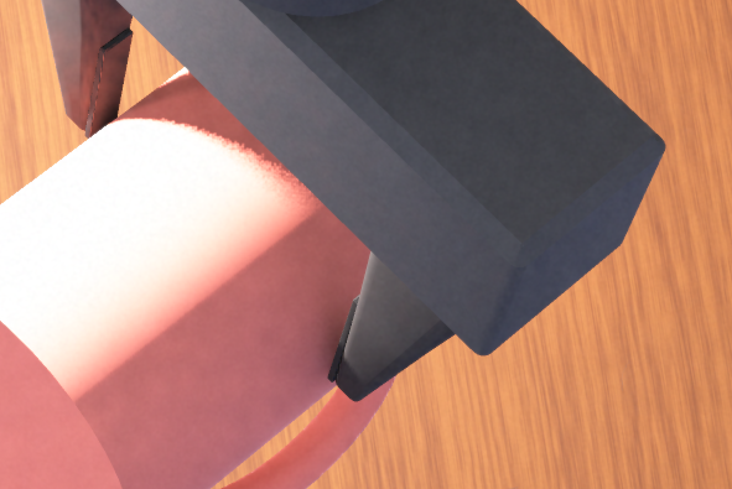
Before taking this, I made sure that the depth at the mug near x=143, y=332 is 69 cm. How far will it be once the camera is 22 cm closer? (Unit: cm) 47 cm
